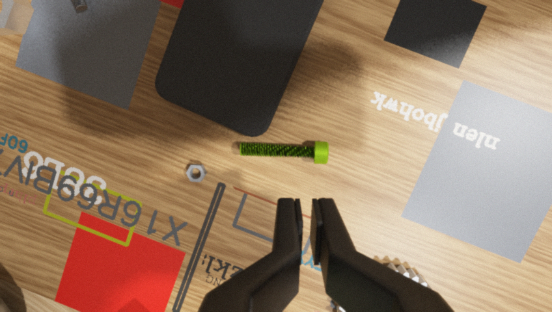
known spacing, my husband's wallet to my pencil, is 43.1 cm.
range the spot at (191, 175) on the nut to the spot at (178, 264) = 5.8 cm.
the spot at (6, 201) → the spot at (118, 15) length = 13.5 cm.
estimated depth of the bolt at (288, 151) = 17.7 cm.
